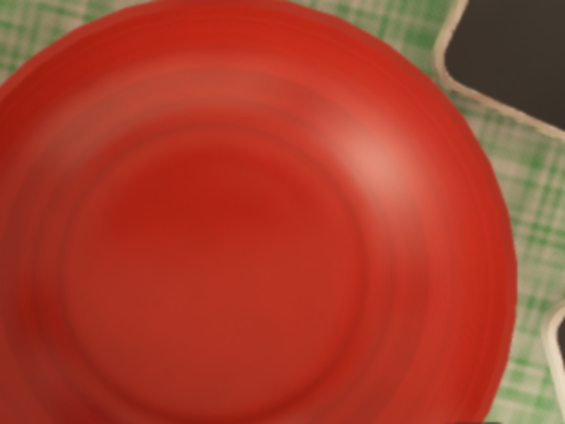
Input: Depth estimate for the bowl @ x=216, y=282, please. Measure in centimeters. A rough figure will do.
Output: 25
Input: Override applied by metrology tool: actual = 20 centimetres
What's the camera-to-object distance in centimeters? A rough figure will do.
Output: 20
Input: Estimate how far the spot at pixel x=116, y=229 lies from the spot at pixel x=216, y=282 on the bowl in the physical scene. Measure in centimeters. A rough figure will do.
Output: 3
